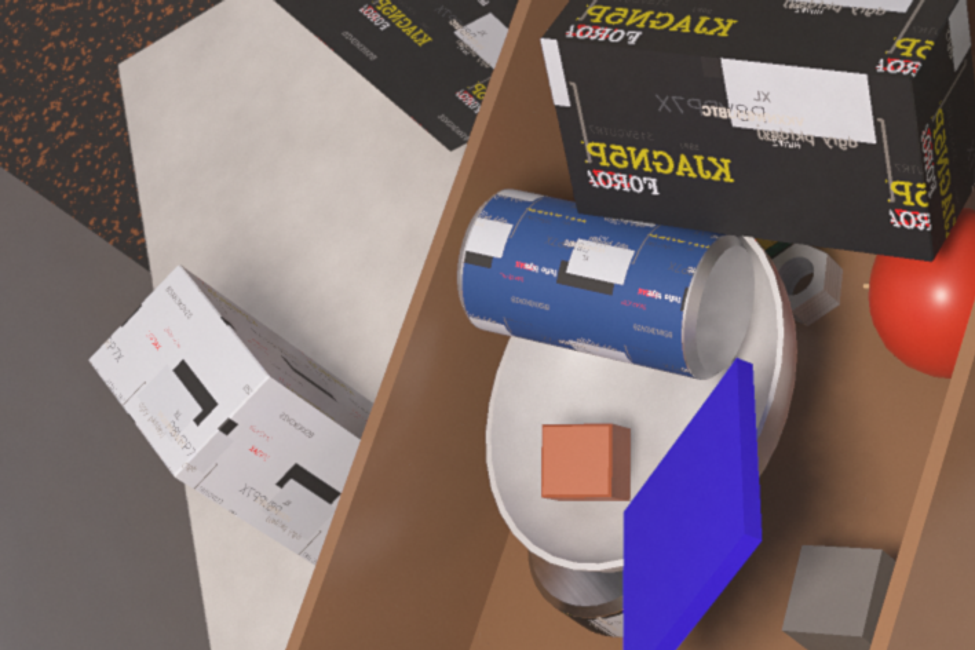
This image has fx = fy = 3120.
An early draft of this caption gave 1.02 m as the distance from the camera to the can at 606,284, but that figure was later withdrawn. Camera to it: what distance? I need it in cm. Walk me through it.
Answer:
Actual size: about 13.3 cm
Edges: (461, 254), (749, 314)
Size in the image = sqrt((749 - 461)^2 + (314 - 254)^2) = 294 px
Depth = focal length * actual size / size in the image = 3120 * 13.3 / 294 = 141.1 cm
